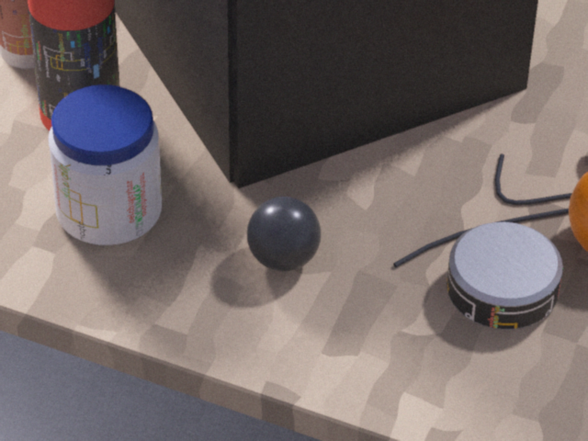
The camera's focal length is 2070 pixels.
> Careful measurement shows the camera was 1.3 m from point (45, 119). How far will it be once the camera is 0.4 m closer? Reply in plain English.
That would be 0.9 m.
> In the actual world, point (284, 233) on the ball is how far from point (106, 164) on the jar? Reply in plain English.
As the crow flies, point (284, 233) on the ball to point (106, 164) on the jar is 0.1 m.
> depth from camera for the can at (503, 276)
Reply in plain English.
The z-distance from the camera to the can at (503, 276) is 1.2 m.
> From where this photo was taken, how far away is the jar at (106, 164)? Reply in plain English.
The camera is separated from the jar at (106, 164) by 1.2 m.
